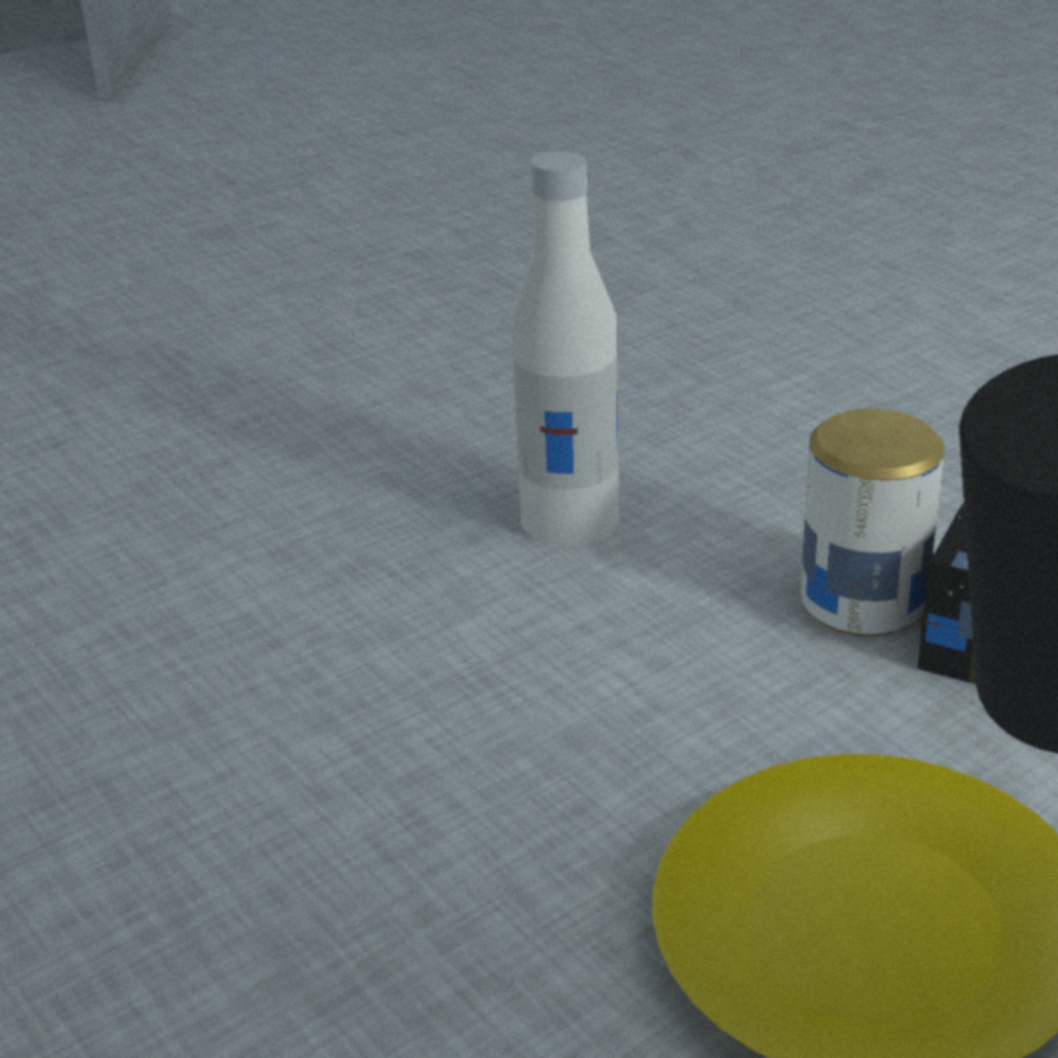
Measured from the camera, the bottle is 928 mm away.
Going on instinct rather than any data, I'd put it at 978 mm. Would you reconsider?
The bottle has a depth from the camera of 928 mm.
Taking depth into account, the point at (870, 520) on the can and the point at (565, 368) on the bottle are 196 mm apart.
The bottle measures 58 mm across.
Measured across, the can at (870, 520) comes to 71 mm.
